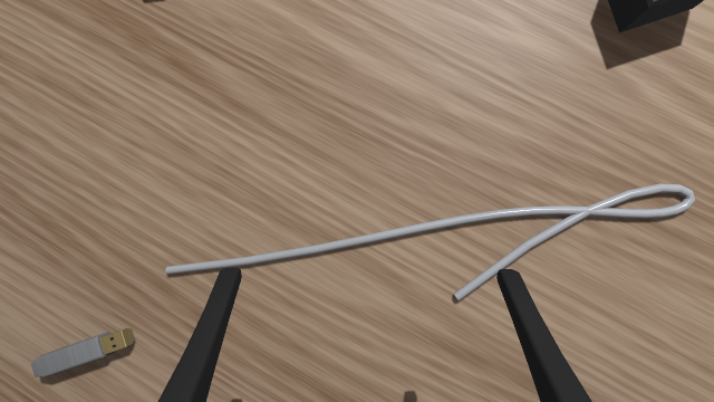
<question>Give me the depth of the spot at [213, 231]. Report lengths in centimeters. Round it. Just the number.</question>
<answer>21</answer>
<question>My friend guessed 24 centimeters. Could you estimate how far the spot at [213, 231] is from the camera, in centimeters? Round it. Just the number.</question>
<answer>21</answer>
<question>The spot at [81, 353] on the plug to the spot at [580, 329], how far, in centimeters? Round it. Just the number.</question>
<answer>23</answer>
